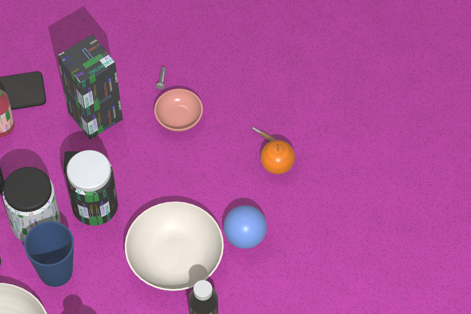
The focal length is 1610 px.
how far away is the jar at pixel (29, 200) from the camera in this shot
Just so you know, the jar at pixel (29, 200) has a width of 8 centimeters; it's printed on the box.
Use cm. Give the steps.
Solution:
Real span ≈ 8.0 cm, as given
Edges: (6, 209), (55, 195)
Span in pixels = √((55 - 6)² + (209 - 195)²) = 51 px
Depth = focal length × real span / span in pixels = 1610 × 8.0 / 51 = 252.5 cm
